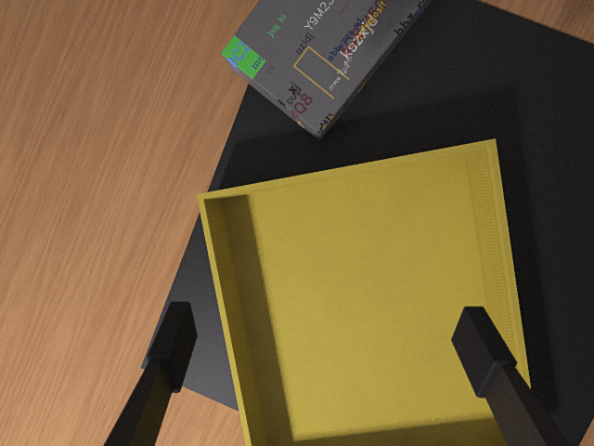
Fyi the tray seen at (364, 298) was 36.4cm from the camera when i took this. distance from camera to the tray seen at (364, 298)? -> The depth is 36.4cm.
